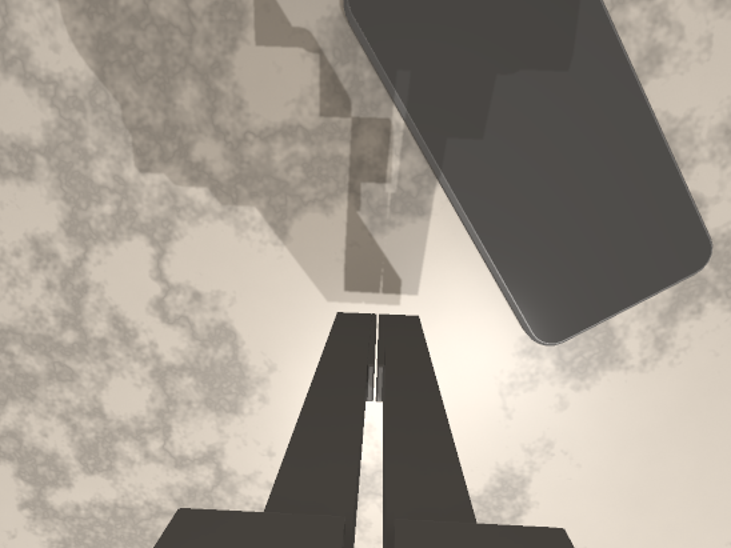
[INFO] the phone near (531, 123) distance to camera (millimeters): 122
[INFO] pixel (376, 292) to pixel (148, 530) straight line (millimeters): 172
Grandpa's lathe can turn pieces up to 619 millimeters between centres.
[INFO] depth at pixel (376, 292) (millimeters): 150
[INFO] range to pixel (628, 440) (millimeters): 159
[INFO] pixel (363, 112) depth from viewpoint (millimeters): 133
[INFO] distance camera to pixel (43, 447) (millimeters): 180
